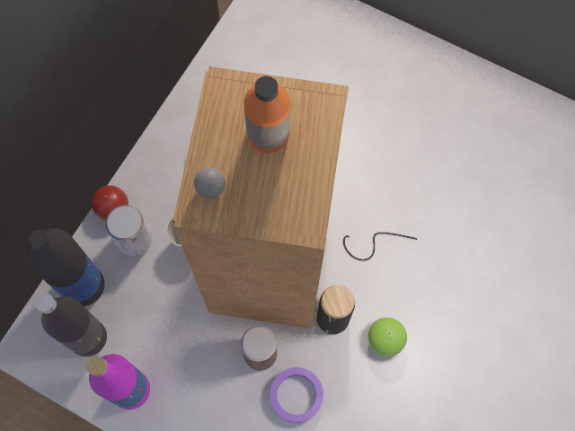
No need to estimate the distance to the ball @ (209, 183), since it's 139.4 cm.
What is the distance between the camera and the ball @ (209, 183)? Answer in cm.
139.4
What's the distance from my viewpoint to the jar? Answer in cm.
189.5
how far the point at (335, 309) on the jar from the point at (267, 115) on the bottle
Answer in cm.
69.6
